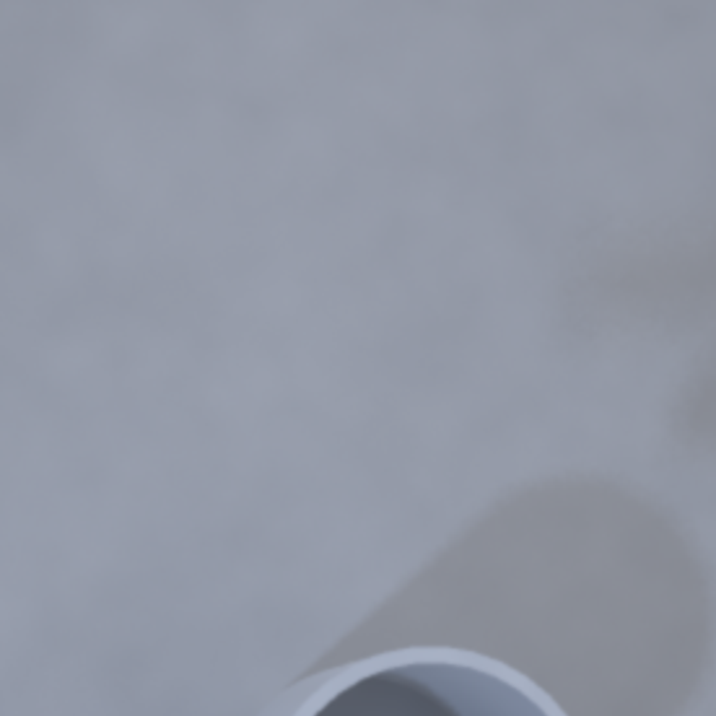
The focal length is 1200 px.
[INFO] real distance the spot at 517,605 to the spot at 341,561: 1.9 inches
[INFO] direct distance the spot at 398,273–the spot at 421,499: 2.5 inches
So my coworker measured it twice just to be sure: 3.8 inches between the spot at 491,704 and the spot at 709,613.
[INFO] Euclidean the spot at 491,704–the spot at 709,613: 3.8 inches
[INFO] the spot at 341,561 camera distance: 12.2 inches
